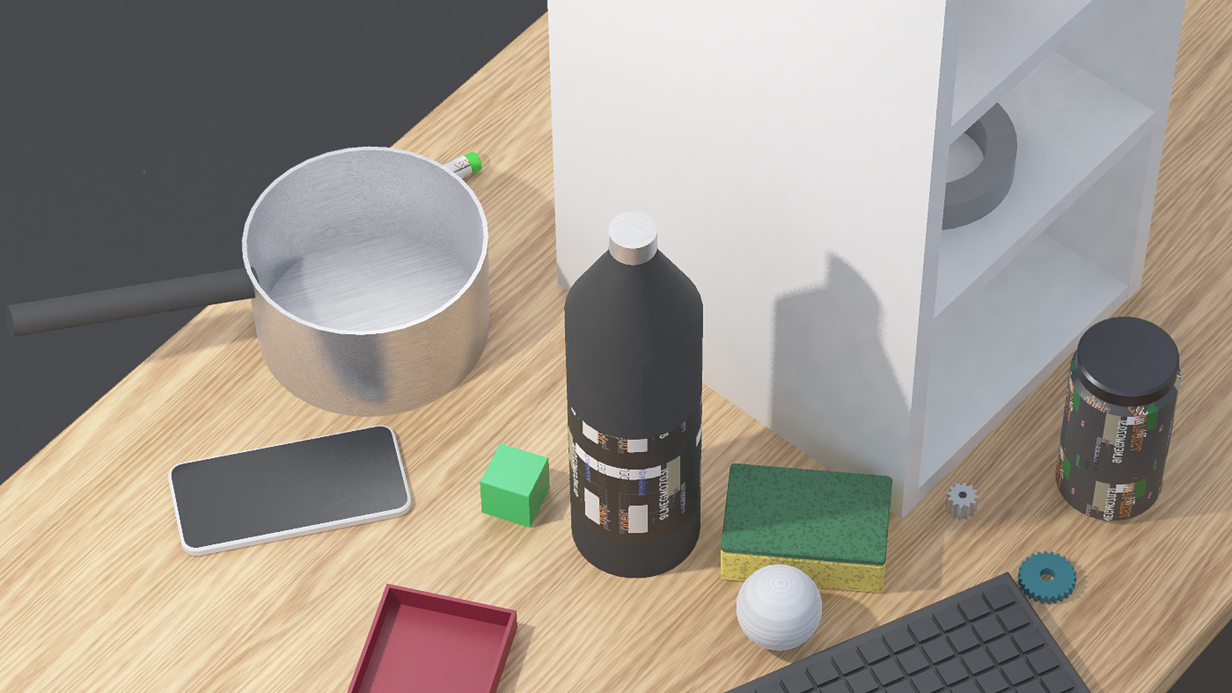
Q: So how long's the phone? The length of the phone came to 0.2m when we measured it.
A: 0.2m
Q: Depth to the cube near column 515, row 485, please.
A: approx. 3.21m
